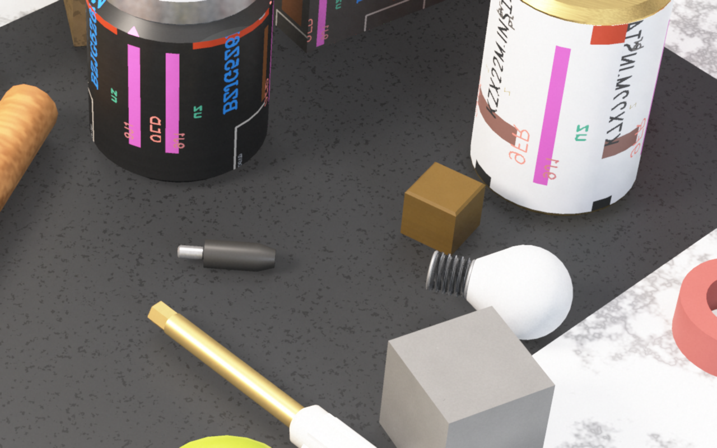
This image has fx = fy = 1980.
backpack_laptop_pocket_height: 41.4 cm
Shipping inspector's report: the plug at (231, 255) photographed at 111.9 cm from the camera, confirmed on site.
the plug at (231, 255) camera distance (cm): 111.9
